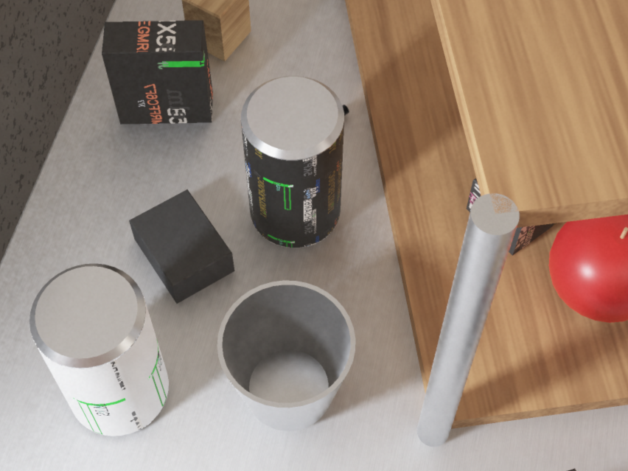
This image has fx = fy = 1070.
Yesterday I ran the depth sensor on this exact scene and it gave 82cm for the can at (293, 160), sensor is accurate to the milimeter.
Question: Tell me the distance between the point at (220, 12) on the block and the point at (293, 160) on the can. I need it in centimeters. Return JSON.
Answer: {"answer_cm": 24.3}

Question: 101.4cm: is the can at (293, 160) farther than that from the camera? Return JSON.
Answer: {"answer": false}

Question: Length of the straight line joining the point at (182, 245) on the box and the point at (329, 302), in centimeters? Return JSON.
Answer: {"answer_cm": 15.8}

